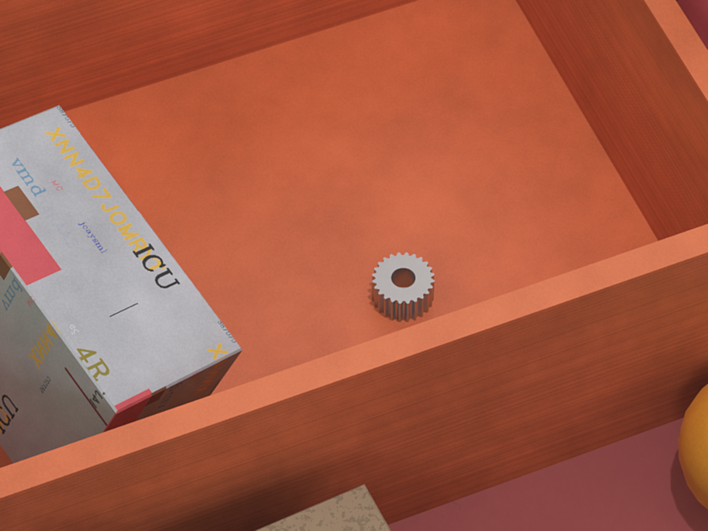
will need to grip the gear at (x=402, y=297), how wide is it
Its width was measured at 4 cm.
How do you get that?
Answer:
Physical span ≈ 4.0 cm (from the question)
There's nothing to calculate: the width is 4.0 cm.
